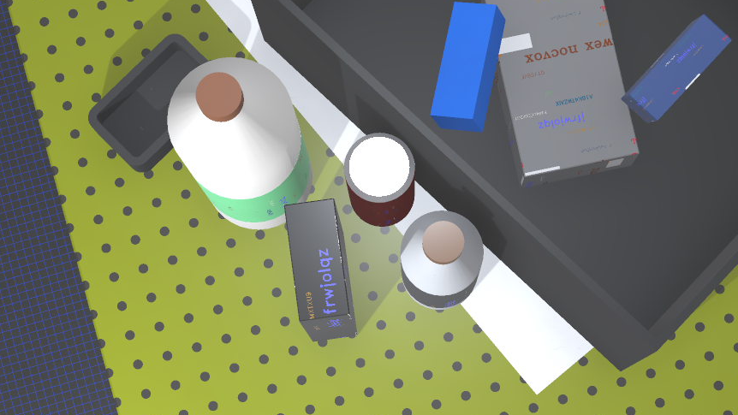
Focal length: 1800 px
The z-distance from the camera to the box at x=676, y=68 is 135 centimetres.
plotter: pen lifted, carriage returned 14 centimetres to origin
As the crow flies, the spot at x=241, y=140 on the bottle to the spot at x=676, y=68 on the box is 35 centimetres.
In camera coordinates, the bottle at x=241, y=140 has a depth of 121 centimetres.
